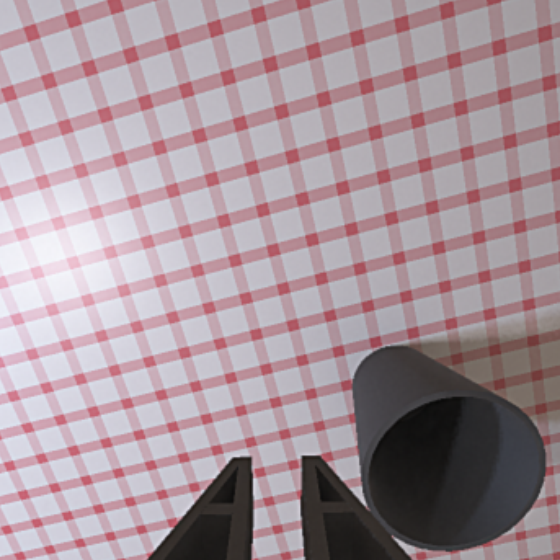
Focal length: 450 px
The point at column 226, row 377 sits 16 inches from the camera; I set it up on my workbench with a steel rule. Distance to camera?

16 inches

